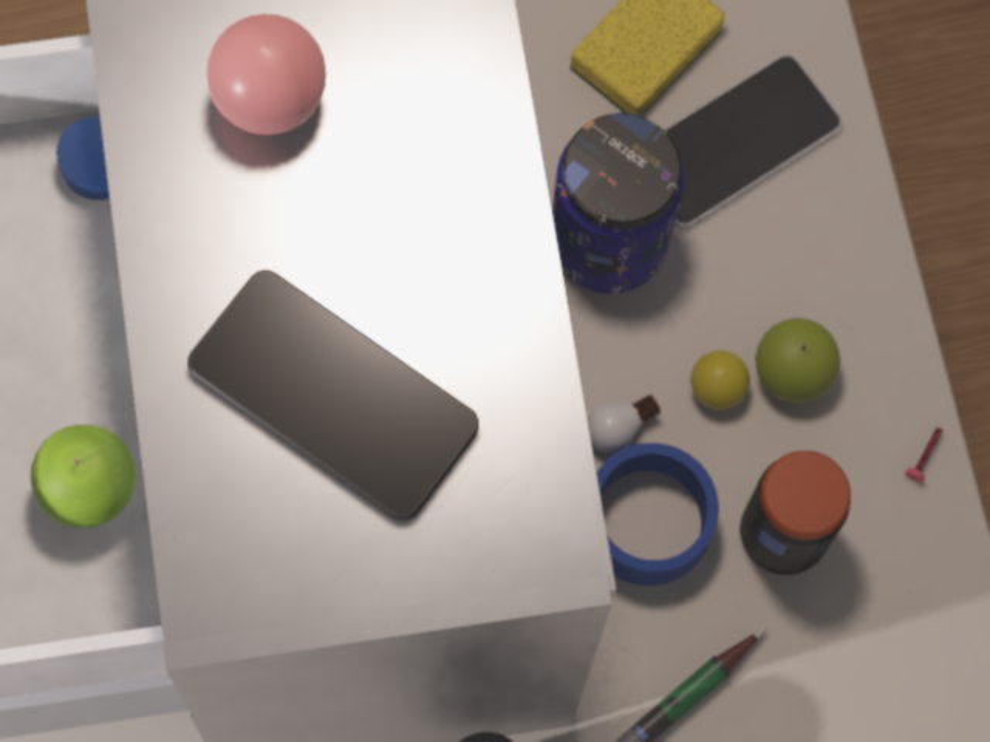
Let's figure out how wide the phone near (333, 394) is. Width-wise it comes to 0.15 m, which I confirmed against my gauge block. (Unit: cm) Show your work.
Actual size = 15.0 cm (from the question)
There's nothing to calculate: the width is 15.0 cm.
